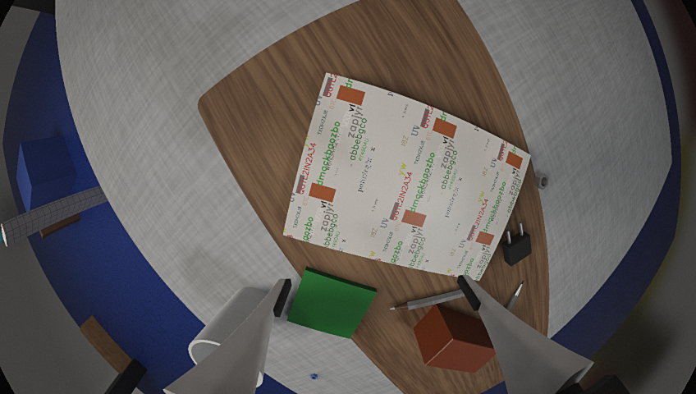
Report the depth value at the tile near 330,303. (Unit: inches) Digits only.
9.4
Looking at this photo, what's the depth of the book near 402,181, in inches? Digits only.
7.5
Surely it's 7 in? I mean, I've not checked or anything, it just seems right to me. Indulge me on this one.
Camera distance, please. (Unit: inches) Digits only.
7.5
